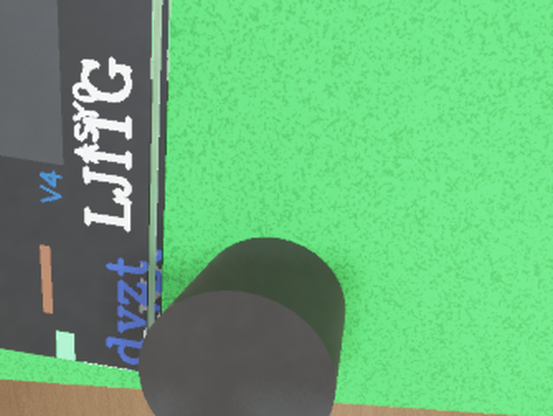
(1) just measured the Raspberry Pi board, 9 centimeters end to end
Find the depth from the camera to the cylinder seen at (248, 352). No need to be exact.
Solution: 11 centimeters
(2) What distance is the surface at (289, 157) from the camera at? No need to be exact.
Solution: 14 centimeters
